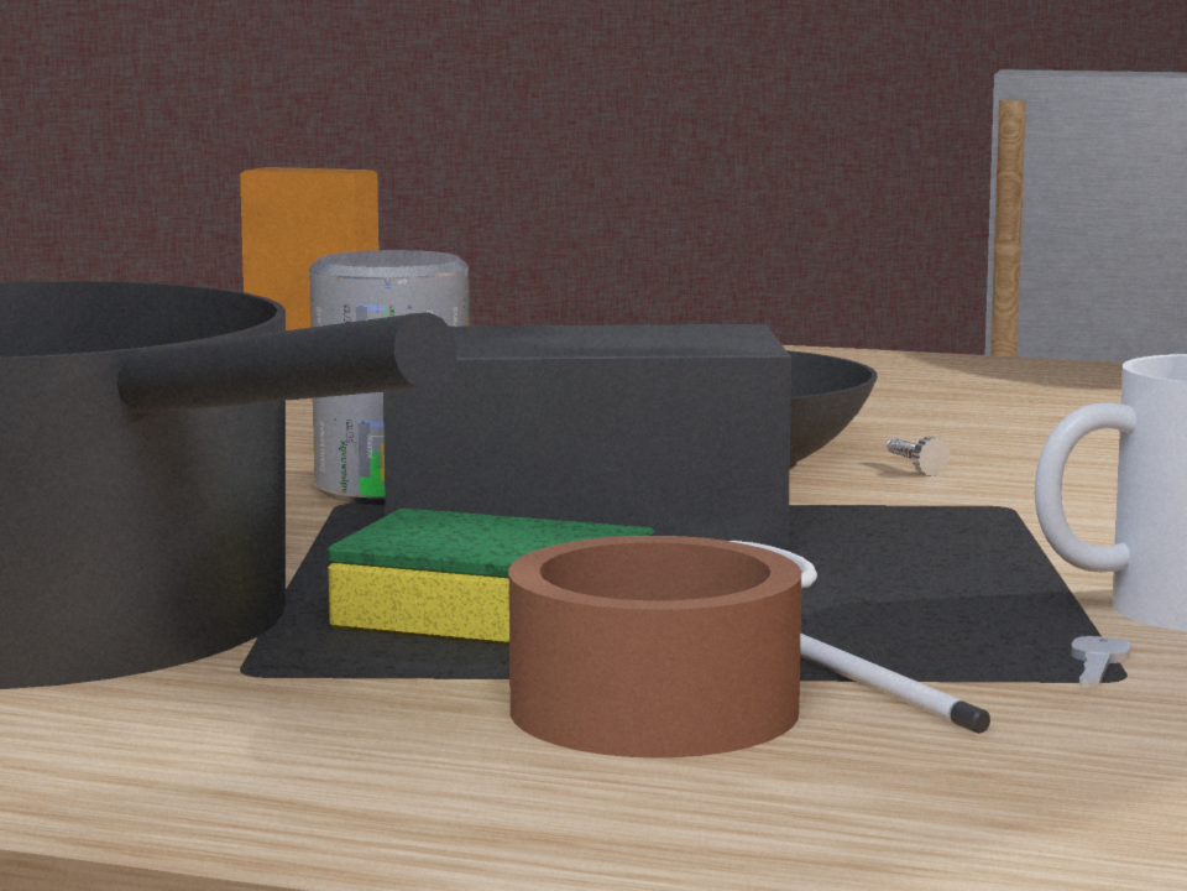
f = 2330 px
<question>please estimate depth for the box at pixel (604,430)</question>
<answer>approximately 97.6 cm</answer>
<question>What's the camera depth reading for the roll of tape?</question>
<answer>approximately 72.2 cm</answer>
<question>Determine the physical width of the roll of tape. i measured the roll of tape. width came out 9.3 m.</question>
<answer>It looks closer to 9.3 cm, so I'd double-check that 9.3 m.</answer>
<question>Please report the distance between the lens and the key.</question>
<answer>approximately 82.6 cm</answer>
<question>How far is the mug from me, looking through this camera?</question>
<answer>approximately 87.2 cm</answer>
